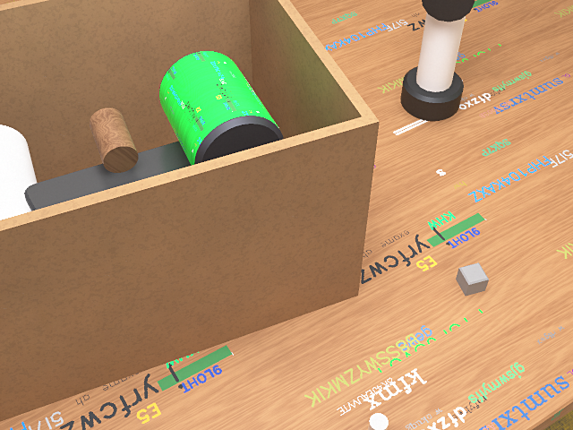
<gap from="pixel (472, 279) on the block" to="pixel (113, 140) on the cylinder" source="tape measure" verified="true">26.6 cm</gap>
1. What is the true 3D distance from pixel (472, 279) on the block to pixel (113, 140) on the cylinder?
26.6 cm
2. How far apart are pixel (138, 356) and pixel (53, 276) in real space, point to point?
approximately 10.8 cm
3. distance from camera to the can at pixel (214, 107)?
approximately 43 cm
